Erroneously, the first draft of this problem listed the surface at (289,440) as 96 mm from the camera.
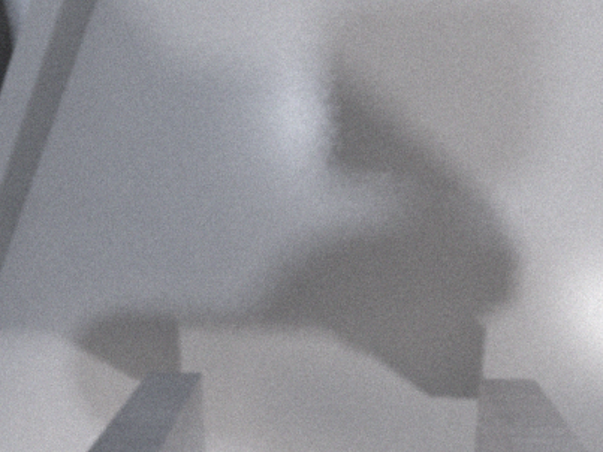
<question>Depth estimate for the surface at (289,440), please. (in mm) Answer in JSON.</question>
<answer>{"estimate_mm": 115}</answer>
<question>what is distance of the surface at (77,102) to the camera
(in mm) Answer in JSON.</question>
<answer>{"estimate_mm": 104}</answer>
